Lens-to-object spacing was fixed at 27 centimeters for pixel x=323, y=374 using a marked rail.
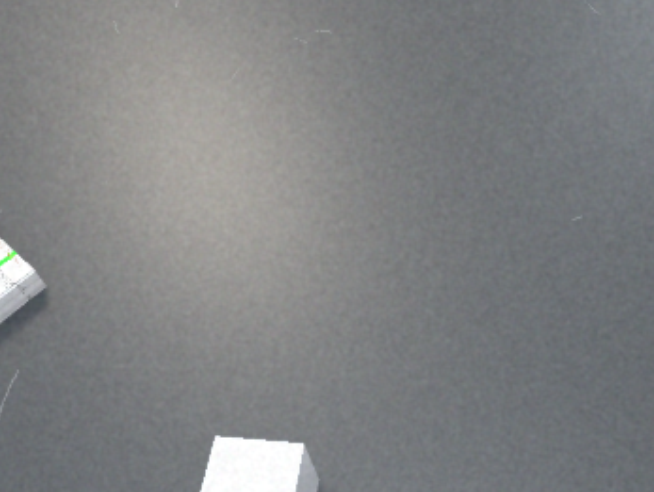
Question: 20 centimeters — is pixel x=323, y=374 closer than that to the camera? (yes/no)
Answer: No

